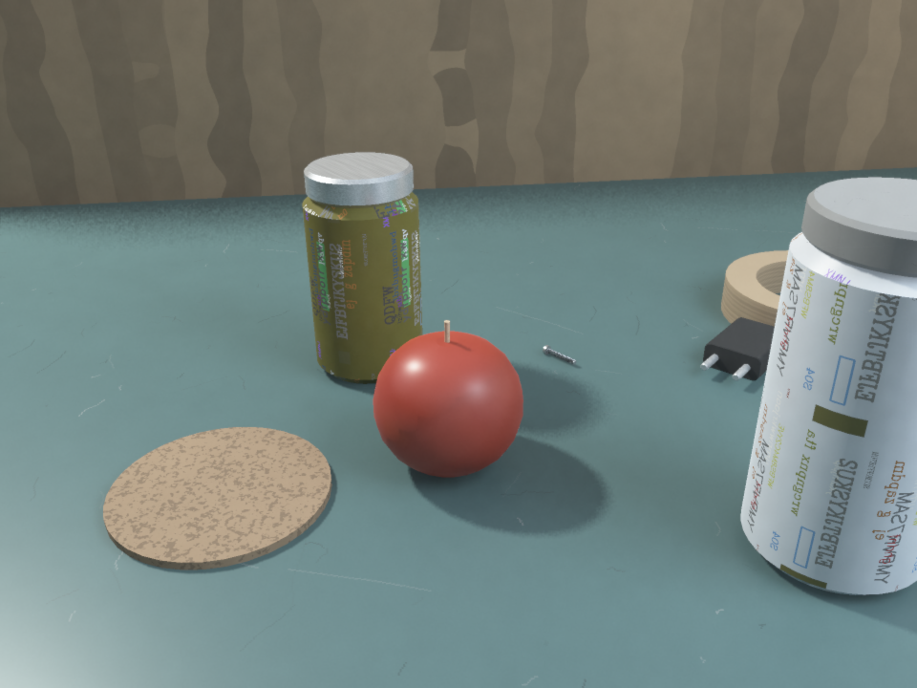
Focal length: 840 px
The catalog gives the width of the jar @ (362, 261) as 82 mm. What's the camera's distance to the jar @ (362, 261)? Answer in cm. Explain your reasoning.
Real size ≈ 8.2 cm, as given
Edges: (309, 272), (419, 264)
Size in the image = √((419 − 309)² + (272 − 264)²) = 110 px
Depth = focal length × real size ÷ size in the image = 840 × 8.2 ÷ 110 = 62.6 cm
